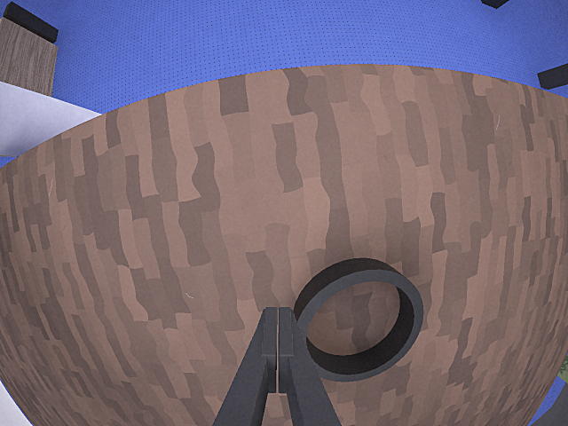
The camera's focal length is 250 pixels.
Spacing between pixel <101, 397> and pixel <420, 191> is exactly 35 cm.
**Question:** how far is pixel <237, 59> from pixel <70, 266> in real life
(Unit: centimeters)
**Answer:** About 104.3 centimetres.

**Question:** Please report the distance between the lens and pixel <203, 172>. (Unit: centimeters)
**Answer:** About 14.2 centimetres.

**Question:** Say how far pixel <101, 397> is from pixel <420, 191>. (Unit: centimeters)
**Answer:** 35 centimetres.

